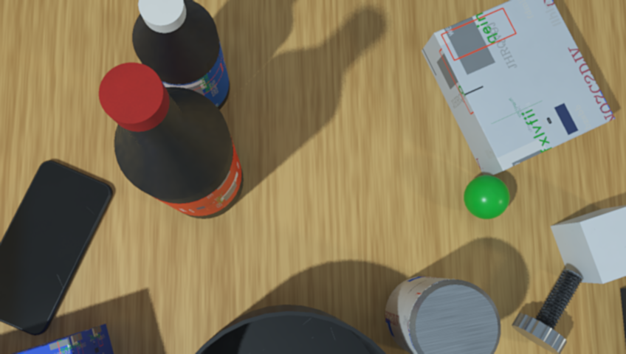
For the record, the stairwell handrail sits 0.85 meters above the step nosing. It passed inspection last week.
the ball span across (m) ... 0.041
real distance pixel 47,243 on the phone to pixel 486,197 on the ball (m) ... 0.412
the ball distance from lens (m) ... 0.549
